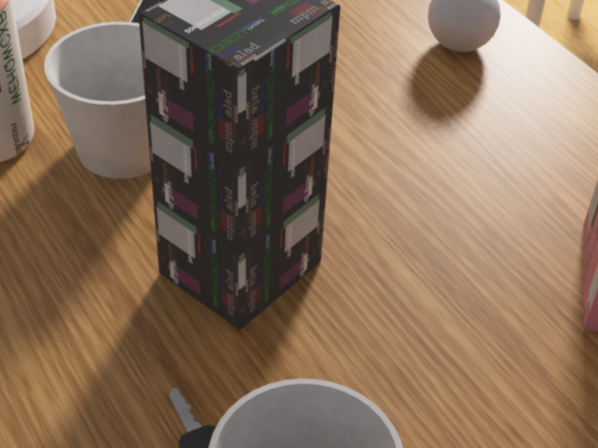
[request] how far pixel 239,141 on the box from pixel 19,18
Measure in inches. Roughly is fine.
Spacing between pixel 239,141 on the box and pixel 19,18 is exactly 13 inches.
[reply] 13 inches.
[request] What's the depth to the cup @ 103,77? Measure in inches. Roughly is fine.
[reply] 29 inches.
